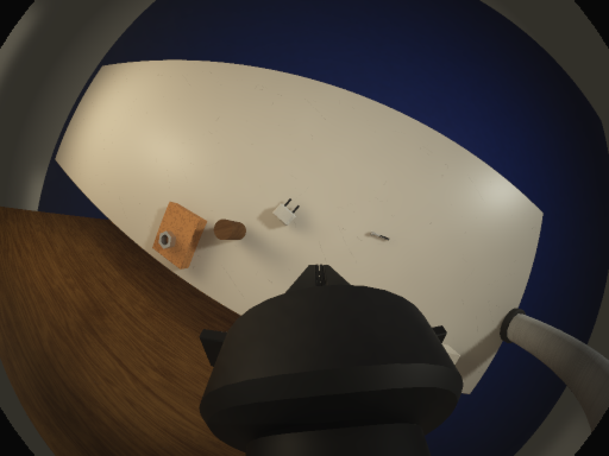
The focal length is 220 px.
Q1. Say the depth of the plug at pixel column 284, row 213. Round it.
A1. 0.38 meters.

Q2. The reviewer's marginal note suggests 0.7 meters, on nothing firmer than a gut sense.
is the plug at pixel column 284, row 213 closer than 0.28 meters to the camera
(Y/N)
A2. N.

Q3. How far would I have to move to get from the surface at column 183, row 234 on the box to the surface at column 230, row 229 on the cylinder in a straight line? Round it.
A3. 0.13 meters.

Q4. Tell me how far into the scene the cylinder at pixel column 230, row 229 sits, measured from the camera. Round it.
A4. 0.34 meters.

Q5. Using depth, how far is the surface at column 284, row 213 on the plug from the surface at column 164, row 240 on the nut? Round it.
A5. 0.26 meters.

